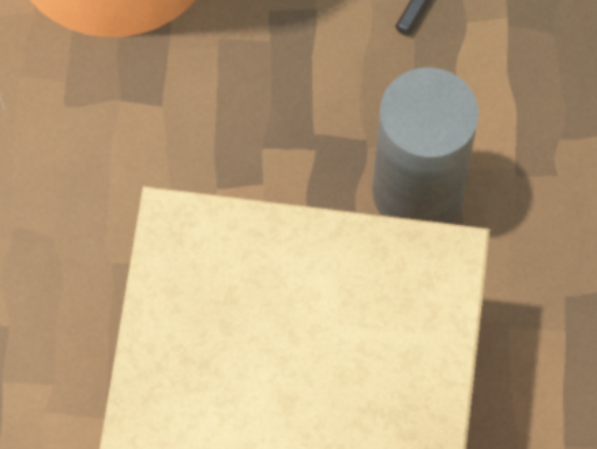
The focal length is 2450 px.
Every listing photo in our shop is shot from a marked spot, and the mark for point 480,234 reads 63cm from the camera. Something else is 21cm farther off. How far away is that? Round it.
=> 84cm
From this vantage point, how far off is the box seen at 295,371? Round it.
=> about 61cm
